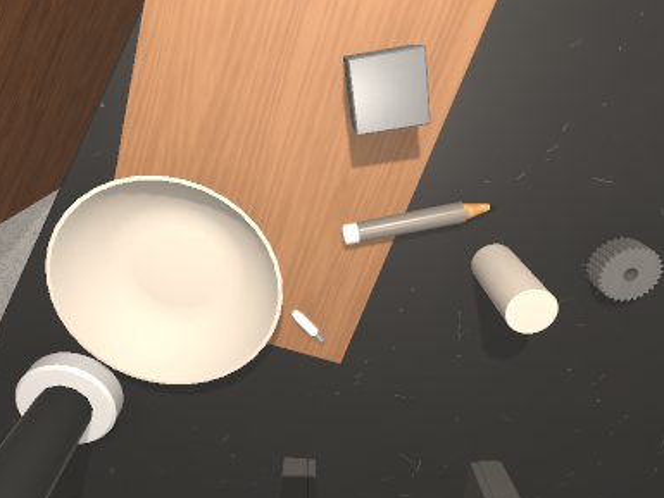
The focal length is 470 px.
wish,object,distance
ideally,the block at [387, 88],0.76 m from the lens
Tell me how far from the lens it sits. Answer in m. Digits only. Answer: 0.284
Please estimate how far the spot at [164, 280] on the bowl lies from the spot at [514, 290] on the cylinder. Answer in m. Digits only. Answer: 0.263
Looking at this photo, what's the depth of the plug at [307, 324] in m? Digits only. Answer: 0.396
